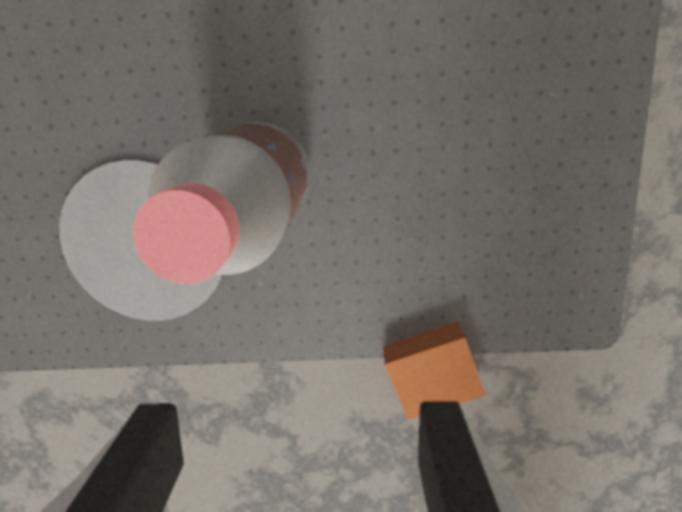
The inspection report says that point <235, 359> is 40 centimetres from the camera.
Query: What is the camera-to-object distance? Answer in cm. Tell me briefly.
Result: The answer is 40 centimetres.
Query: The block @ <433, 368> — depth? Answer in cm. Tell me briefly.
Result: The camera is 36.4 centimetres from the block @ <433, 368>.
